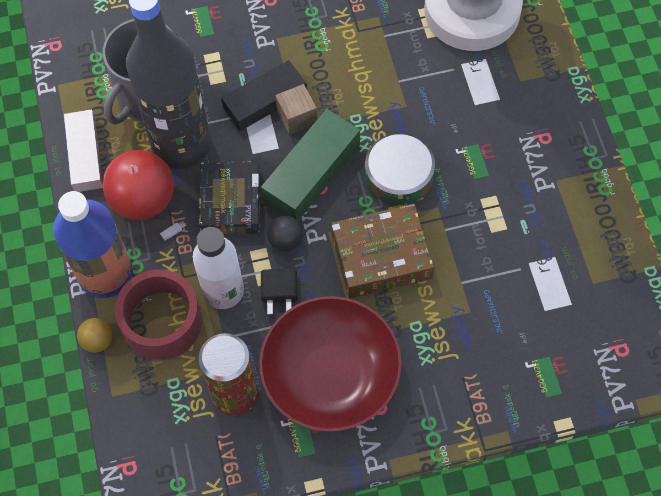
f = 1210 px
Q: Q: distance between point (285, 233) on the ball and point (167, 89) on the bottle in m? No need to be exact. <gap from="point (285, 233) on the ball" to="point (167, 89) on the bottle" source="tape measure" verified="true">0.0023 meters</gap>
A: About 0.2 meters, going by the photo. Is 0.0023 meters a typo?
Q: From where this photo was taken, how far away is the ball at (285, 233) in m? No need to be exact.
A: Around 1.4 meters
